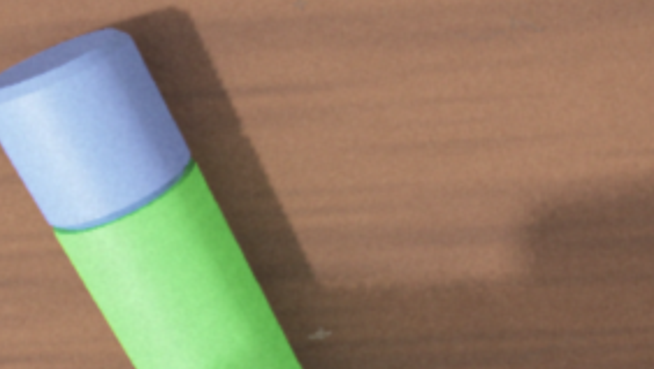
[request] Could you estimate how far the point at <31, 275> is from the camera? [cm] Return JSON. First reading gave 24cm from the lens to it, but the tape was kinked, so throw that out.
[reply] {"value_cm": 12.1}
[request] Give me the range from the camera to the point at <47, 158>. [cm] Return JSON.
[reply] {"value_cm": 9.7}
